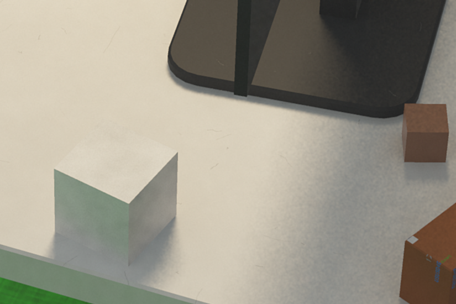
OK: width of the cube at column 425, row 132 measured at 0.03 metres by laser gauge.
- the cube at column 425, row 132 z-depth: 1.93 metres.
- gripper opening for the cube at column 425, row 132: 0.03 metres.
